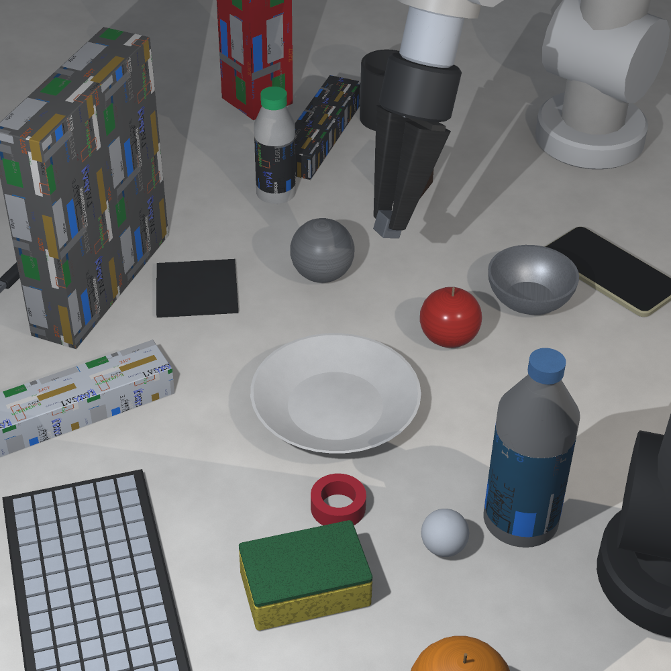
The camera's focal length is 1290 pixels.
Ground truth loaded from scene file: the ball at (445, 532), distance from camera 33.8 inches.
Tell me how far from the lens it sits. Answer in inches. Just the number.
33.8
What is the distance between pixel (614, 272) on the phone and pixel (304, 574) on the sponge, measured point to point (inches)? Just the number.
16.8
